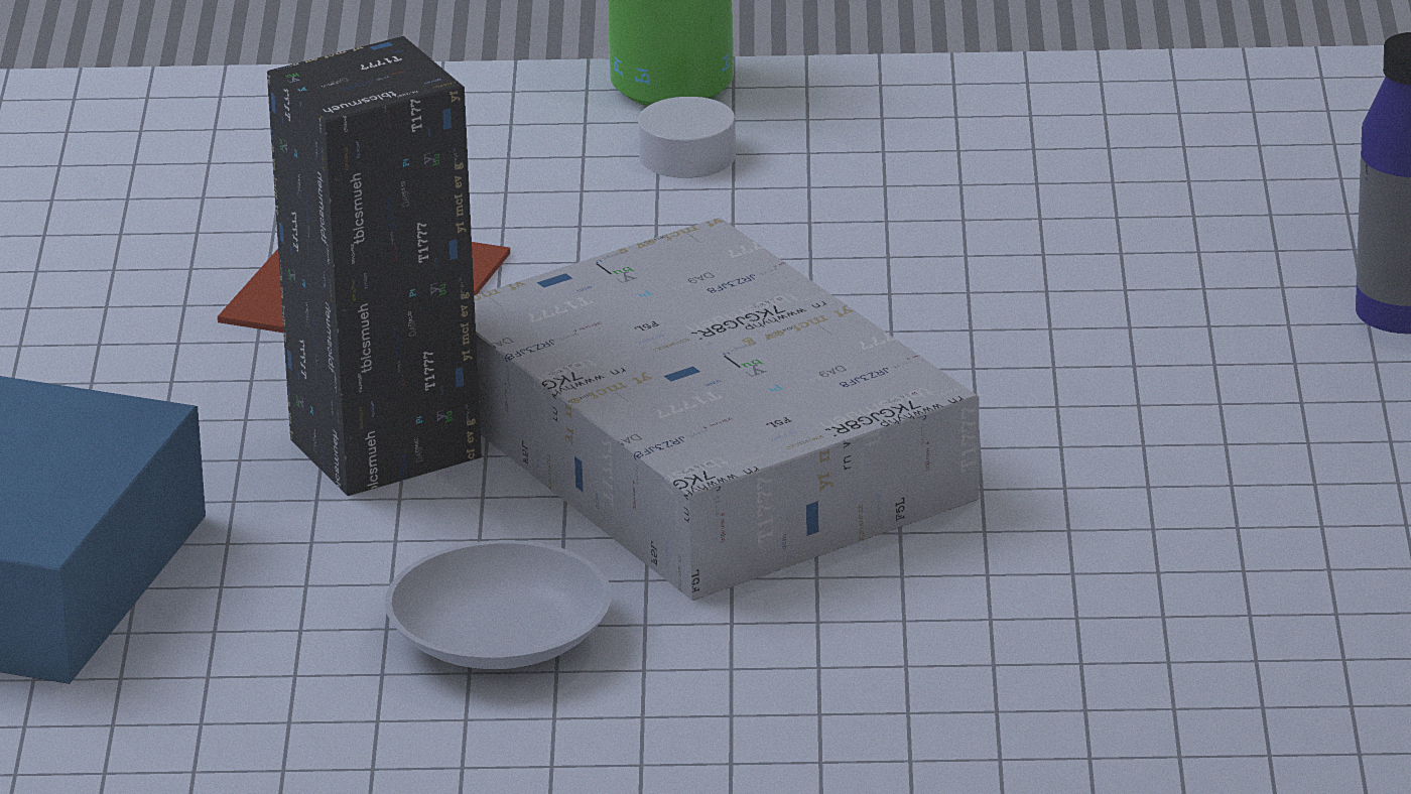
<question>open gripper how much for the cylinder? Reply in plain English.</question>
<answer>Something like 0.05 metres.</answer>
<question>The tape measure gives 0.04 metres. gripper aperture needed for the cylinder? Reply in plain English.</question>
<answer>0.04 metres wide.</answer>
